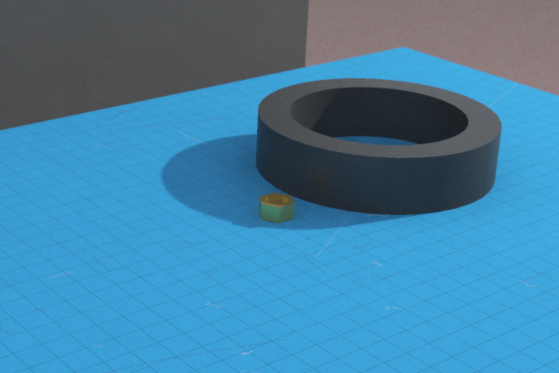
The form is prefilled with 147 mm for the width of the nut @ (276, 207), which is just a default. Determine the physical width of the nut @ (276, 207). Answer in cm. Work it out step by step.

Distance ≈ 42.6 cm
Opposite edges: (259, 207), (293, 207)
Apparent span = 293 - 259 = 34 px
Focal length ≈ 1110 px
True span = distance * apparent span / focal length = 42.6 * 34 / 1110 = 1.3 cm
